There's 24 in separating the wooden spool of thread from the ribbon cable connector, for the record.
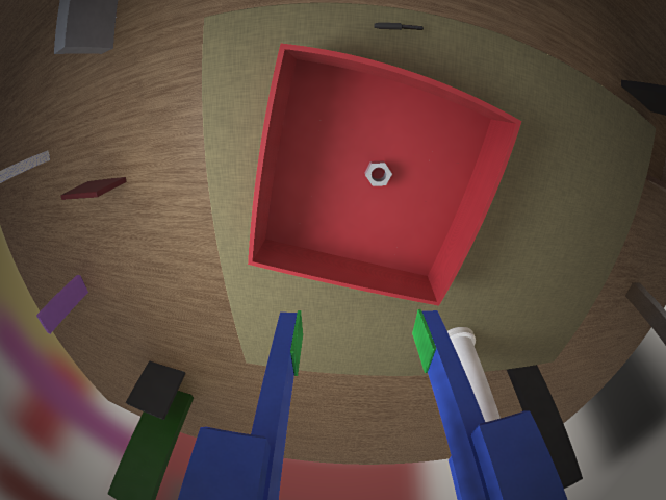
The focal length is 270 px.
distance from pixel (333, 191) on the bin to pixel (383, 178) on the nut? 3 in.
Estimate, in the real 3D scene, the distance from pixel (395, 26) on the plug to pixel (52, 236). 115.1 in.
